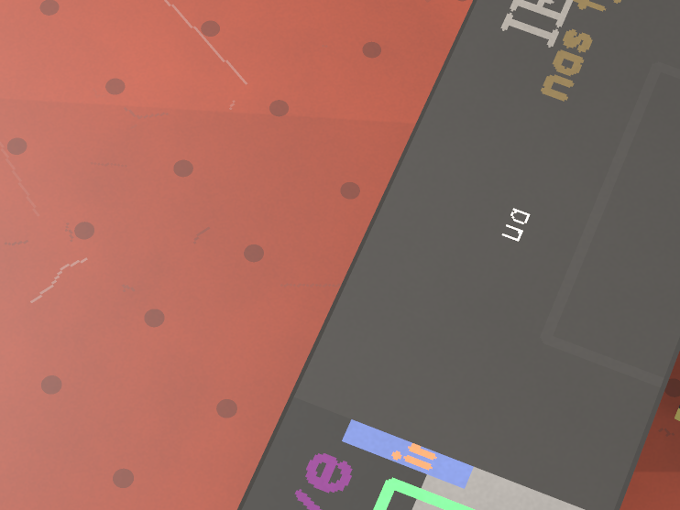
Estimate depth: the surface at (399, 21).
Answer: 0.586 m.
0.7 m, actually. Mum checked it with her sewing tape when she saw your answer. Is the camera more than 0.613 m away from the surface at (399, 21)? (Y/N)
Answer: Y.
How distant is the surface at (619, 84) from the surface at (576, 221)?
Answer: 0.034 m.
